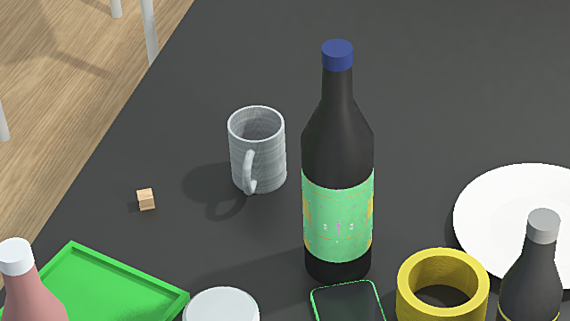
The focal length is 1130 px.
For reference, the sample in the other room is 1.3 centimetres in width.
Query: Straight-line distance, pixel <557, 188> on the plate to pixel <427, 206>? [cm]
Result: Looks like 16.1 centimetres.
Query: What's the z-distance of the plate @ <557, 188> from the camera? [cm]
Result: 135.6 centimetres or so.
